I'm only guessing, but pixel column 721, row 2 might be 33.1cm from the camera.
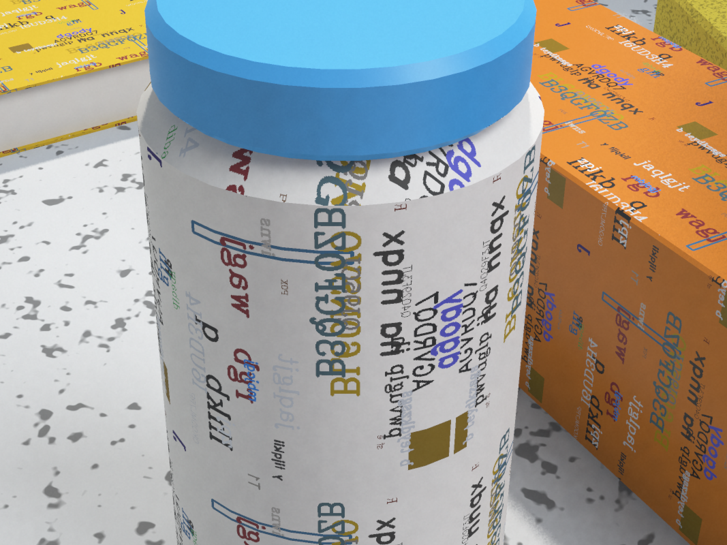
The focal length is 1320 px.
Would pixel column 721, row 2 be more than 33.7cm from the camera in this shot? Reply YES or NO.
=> YES
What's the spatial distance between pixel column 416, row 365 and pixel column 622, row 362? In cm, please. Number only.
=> 9.2
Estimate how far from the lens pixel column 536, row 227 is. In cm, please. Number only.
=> 31.1
